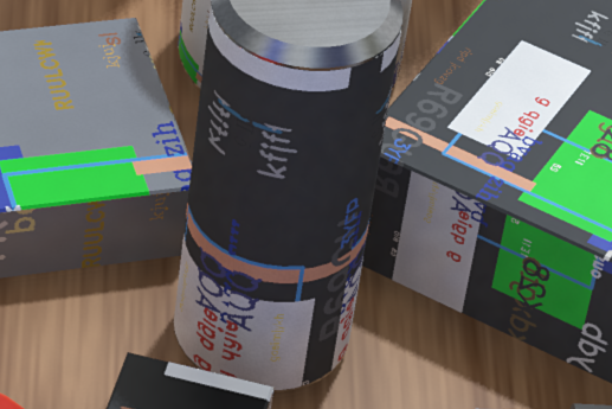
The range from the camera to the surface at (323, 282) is 92 cm.
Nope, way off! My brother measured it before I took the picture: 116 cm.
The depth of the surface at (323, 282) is 116 cm.
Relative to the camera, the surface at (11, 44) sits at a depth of 127 cm.
